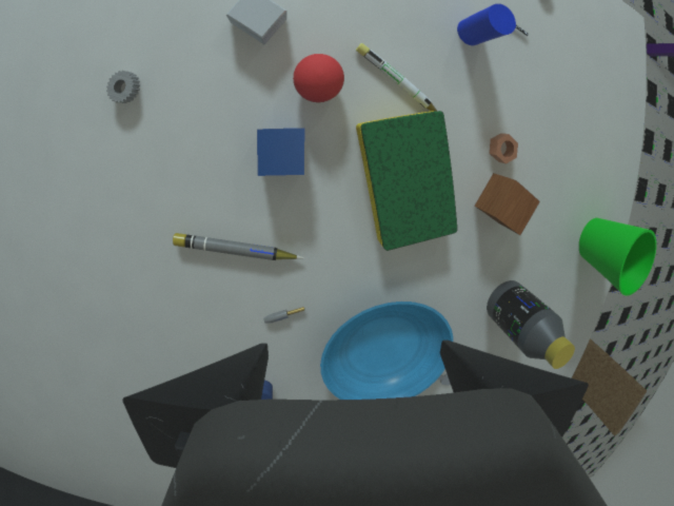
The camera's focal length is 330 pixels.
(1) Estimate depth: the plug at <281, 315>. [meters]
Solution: 0.318
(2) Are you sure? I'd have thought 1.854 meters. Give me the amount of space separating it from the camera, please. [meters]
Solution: 0.318
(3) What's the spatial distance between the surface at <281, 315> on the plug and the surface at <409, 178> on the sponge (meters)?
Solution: 0.175
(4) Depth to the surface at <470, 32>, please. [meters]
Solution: 0.227
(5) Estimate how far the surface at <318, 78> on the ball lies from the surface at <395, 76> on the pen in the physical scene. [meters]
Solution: 0.074
